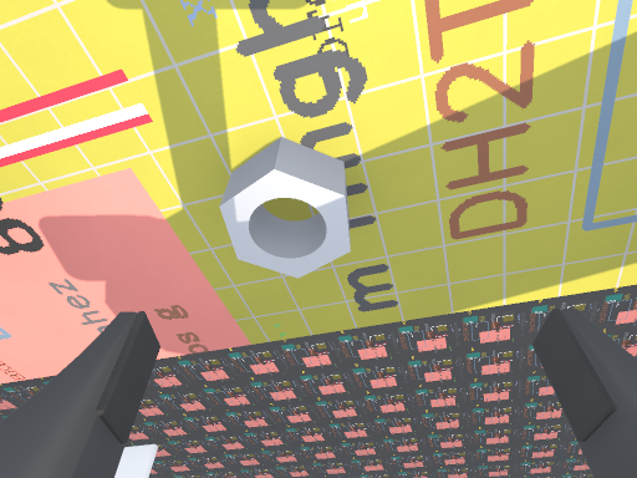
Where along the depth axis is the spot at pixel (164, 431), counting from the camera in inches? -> 81.2
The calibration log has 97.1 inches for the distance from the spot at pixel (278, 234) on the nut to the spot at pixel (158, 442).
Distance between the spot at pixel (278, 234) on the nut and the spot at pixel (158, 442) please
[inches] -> 97.1
